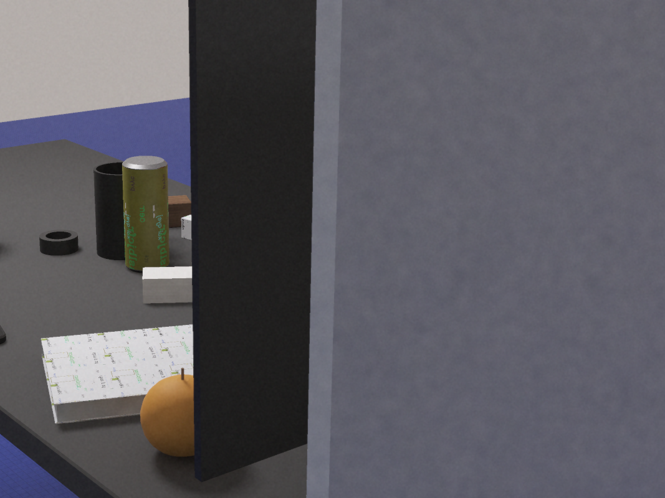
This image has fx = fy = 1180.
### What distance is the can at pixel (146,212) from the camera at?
Roughly 54.5 in.

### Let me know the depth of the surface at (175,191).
Somewhere near 69.2 in.

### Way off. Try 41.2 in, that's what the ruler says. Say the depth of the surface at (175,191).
No need to estimate: it's 41.2 in.

